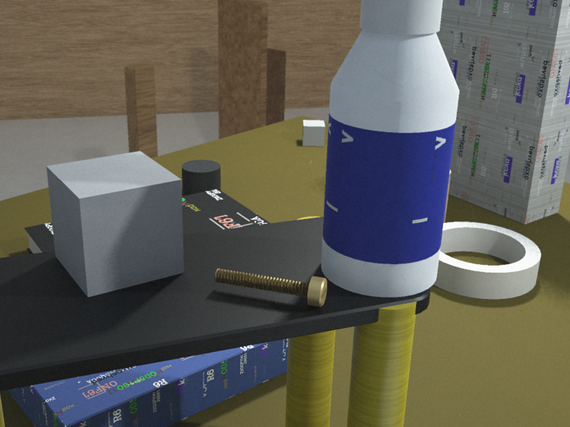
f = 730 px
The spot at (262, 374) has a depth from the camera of 18.5 inches.
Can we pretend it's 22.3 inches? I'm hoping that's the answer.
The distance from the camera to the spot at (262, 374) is 18.5 inches.
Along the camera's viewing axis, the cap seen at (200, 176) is 29.6 inches out.
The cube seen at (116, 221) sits 11.1 inches from the camera.
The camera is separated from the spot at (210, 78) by 158.9 inches.
